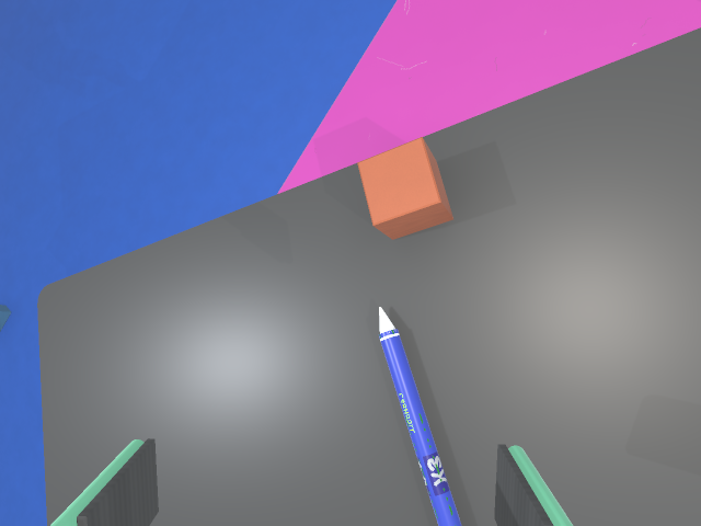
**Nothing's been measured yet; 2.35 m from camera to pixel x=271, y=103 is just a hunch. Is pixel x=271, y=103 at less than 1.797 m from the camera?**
Yes.

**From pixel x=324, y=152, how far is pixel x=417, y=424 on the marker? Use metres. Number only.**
0.177

